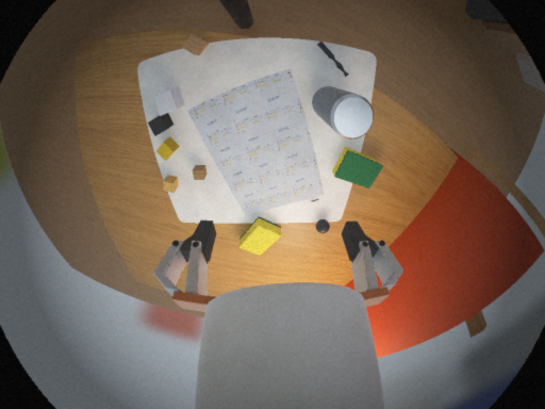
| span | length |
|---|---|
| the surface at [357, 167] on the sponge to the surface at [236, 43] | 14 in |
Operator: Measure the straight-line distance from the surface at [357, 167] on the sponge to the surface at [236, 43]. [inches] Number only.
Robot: 14
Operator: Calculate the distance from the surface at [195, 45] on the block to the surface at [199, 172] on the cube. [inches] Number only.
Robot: 10.3
